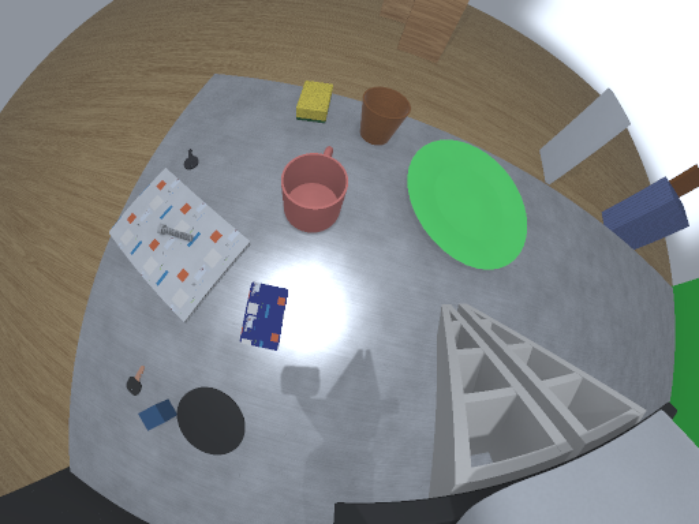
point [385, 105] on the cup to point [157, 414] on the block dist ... 0.59 m
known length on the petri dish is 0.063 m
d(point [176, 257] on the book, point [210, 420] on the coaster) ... 0.24 m
